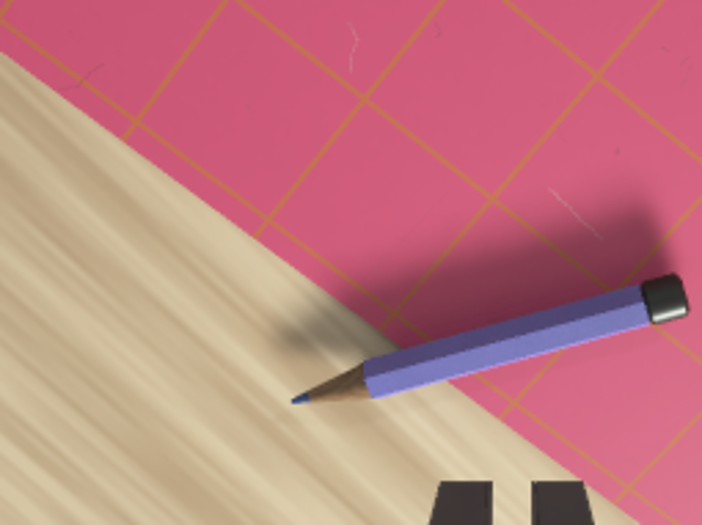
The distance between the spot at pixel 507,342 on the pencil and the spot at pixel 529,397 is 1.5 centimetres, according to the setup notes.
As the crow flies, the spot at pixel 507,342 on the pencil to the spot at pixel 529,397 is 1.5 centimetres.
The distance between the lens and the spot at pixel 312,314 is 18.2 centimetres.
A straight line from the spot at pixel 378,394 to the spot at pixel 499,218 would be 3.4 centimetres long.
